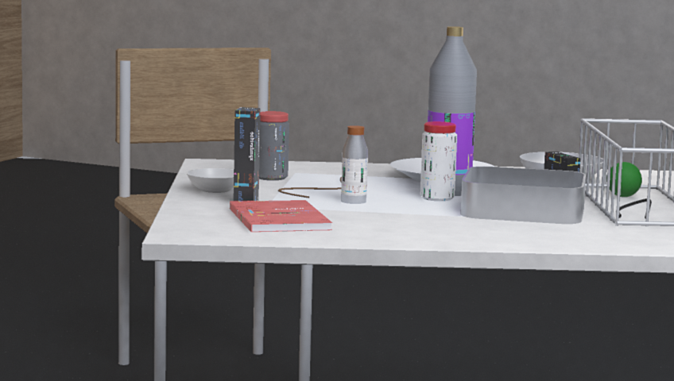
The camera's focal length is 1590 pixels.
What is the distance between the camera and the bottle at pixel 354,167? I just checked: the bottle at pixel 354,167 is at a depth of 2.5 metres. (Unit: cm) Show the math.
Distance = 250.0 cm, as given
Answer: 250.0 cm
